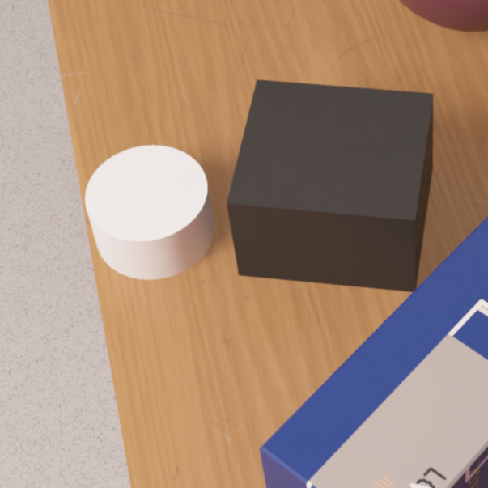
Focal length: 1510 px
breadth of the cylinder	3.8 centimeters
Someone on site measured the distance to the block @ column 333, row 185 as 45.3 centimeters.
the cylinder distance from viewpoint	47.1 centimeters
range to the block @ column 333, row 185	45.3 centimeters
